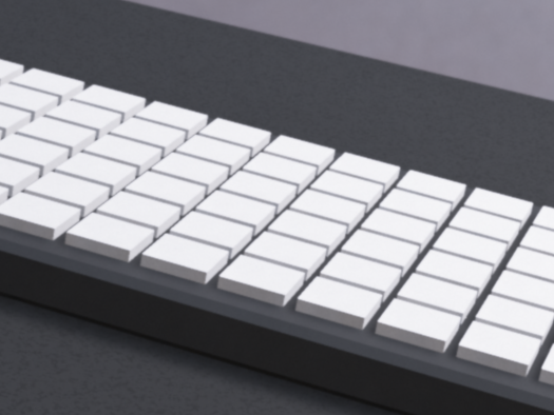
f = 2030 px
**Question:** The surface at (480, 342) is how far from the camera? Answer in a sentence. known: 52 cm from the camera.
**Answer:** That's given as 52 cm.

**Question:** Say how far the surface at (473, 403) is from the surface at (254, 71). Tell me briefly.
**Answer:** Straight line: 30.1 cm.

